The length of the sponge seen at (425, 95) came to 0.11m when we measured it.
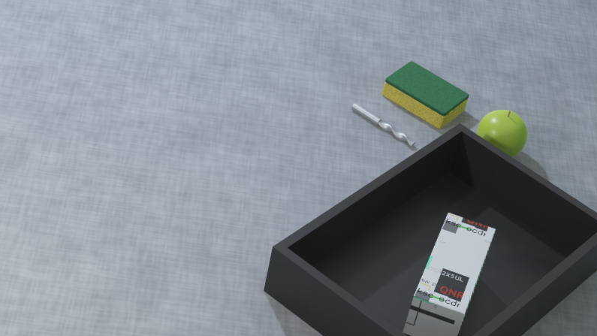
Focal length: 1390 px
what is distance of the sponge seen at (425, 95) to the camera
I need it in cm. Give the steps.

True size ≈ 11.0 cm (as stated)
Edges: (392, 74), (459, 114)
Size in pixels = √((459 − 392)² + (114 − 74)²) = 78 px
Distance = focal length × true size / size in pixels = 1390 × 11.0 / 78 = 196.0 cm
